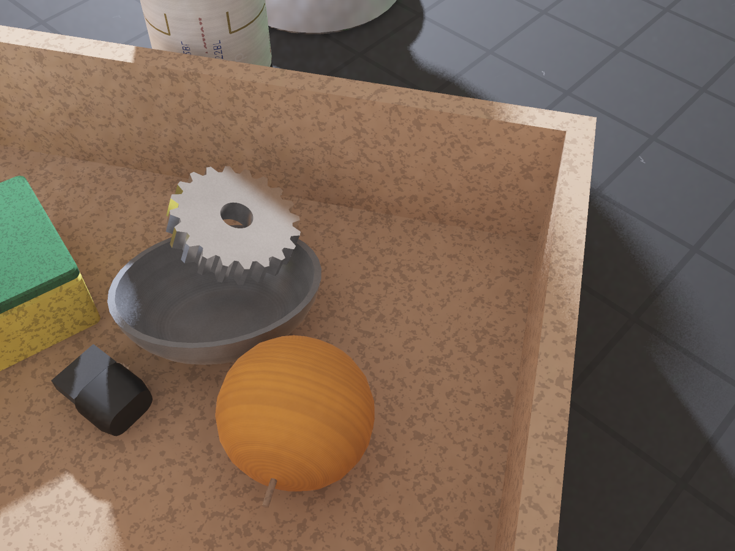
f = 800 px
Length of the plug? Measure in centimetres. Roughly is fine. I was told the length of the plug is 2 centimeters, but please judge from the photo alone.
Approx. 4 centimeters
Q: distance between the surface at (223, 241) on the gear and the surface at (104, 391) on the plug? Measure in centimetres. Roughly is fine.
Approx. 8 centimeters
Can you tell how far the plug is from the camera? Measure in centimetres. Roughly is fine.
Approx. 32 centimeters
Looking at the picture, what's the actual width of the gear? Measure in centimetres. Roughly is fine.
Approx. 6 centimeters
